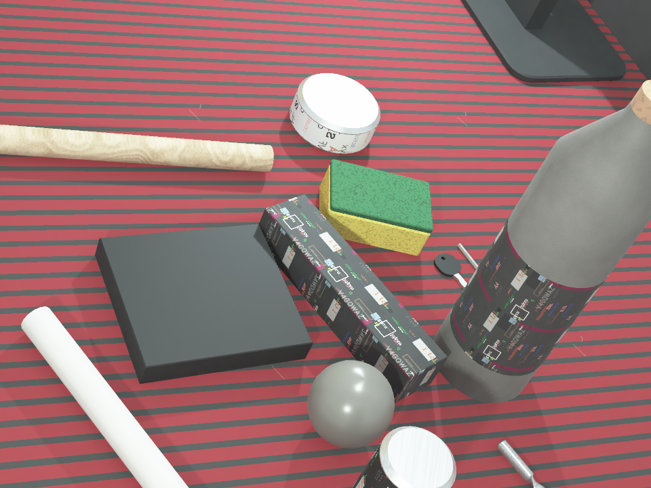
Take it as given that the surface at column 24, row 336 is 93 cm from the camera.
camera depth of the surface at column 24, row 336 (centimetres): 93
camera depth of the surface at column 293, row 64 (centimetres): 127
